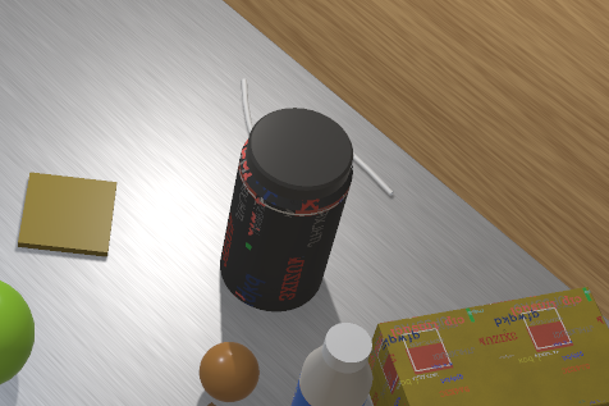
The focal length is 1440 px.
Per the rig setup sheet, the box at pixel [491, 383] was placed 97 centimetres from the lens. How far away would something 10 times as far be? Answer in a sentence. That comes to 970 centimetres.
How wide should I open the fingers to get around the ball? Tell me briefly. 4.1 centimetres
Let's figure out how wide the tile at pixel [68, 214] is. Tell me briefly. 6.7 centimetres
